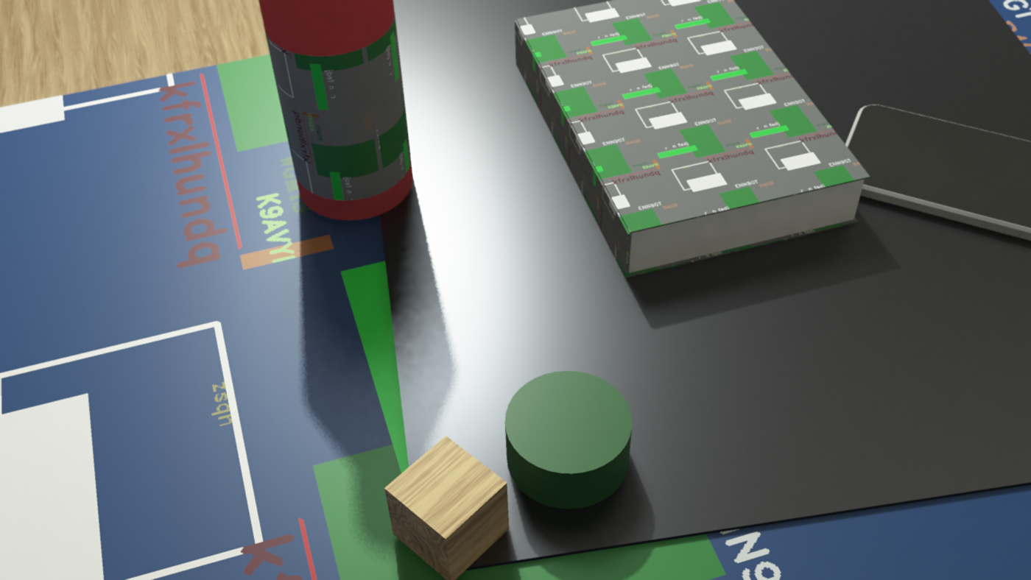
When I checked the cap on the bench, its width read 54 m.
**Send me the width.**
It looks closer to 54 millimetres, so I'd double-check that 54 m.

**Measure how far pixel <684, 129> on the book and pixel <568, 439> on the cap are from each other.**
~215 millimetres

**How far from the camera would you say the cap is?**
~510 millimetres

